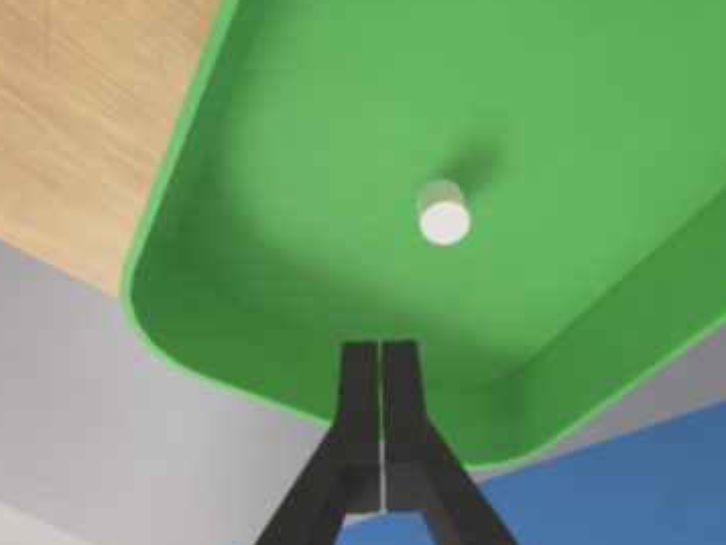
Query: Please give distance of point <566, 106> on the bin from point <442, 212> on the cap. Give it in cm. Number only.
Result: 7.4
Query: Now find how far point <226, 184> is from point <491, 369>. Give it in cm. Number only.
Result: 20.4
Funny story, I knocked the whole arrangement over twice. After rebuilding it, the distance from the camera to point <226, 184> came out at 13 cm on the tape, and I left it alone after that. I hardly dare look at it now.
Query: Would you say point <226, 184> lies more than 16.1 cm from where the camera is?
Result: no
